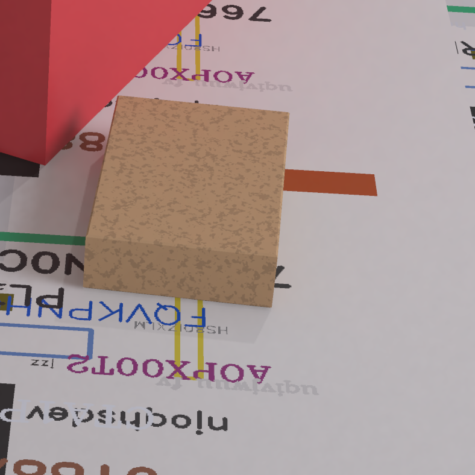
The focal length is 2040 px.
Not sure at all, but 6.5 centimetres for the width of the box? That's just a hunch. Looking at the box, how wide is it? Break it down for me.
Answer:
Distance ~ 82.0 cm
Opposite edges: (96, 191), (281, 210)
Span in pixels = sqrt((281 - 96)**2 + (210 - 191)**2) = 186 px
Real span = distance * span in pixels / focal length = 82.0 * 186 / 2040 = 7.5 cm
